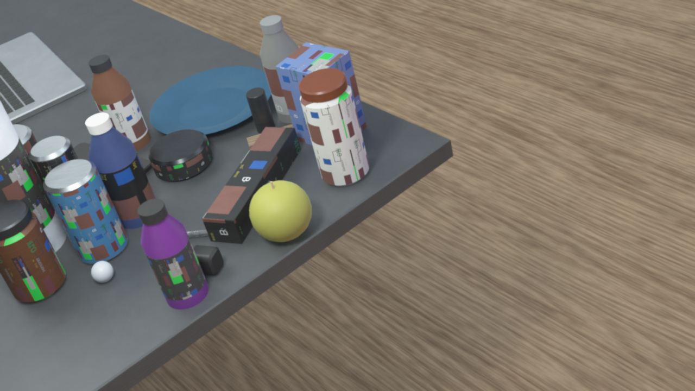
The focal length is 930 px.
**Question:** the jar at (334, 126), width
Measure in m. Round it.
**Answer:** ~0.06 metres.

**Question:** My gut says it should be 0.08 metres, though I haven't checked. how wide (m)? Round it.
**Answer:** ~0.06 metres.

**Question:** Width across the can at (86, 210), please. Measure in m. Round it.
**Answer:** ~0.06 metres.

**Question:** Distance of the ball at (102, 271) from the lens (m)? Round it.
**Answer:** ~1.13 metres.

